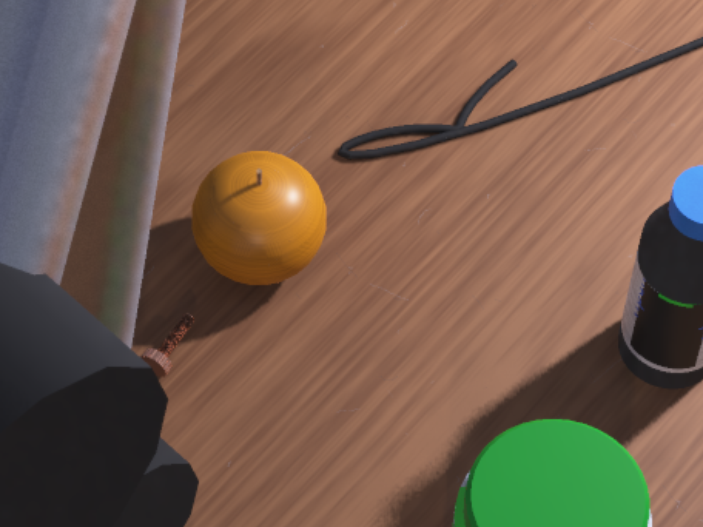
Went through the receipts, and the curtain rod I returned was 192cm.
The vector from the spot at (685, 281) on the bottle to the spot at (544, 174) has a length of 15cm.
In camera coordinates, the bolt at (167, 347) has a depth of 120cm.
